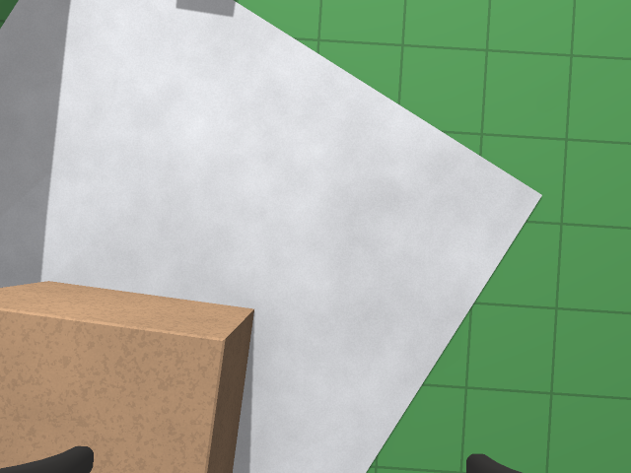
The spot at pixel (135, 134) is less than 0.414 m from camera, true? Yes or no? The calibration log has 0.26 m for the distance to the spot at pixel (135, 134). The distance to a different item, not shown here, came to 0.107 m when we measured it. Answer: Yes.
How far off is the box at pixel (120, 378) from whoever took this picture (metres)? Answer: 0.177 m.
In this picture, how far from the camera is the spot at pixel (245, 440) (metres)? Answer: 0.257 m.
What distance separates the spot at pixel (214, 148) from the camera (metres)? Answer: 0.259 m.
